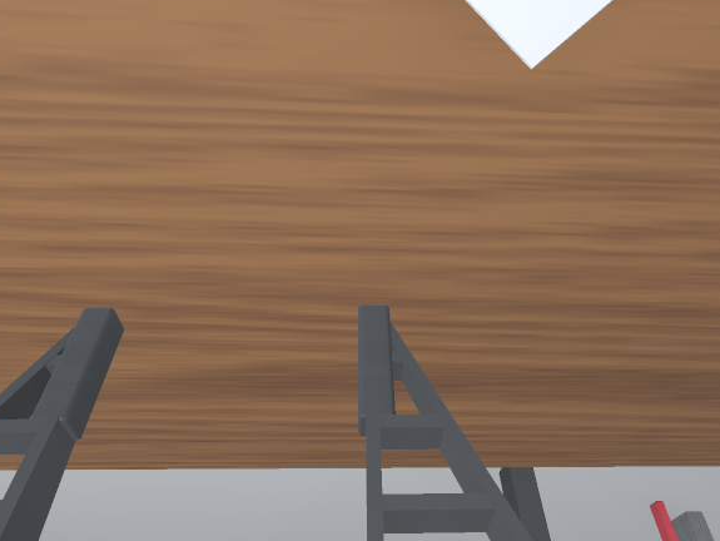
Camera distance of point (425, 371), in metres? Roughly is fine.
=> The camera is 0.35 meters from point (425, 371).
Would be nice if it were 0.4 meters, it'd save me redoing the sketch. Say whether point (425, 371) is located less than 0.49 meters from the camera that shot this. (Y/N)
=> Y
